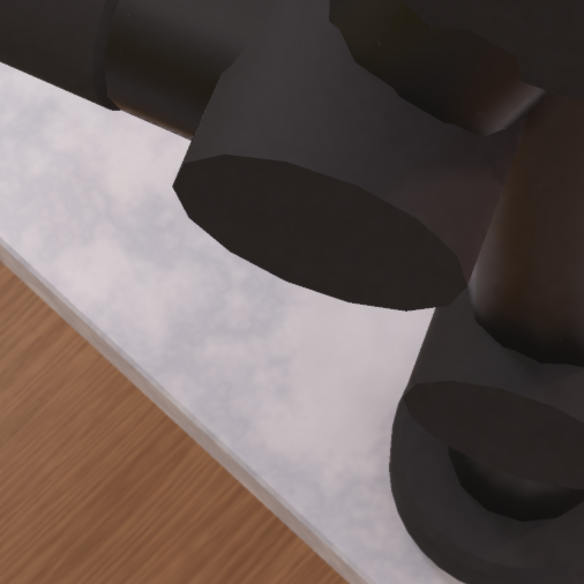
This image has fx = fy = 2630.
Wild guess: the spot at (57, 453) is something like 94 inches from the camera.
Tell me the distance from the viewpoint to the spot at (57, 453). 76.9 inches
